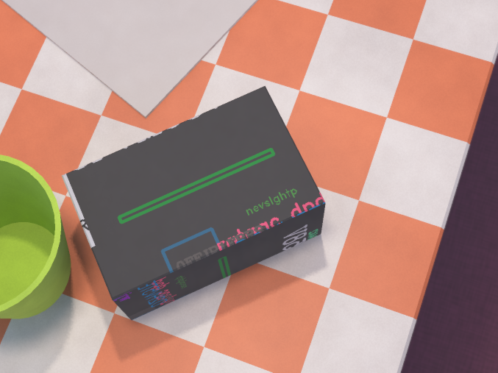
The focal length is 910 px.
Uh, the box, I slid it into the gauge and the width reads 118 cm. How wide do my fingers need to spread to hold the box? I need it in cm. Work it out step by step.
118 cm can't be right, so I'll go by the picture.
Distance ≈ 47.0 cm
Edges: (92, 249), (301, 156)
Apparent size = √((301 - 92)² + (249 - 156)²) = 229 px
Actual size = distance · apparent size / focal length = 47.0 · 229 / 910 = 11.8 cm
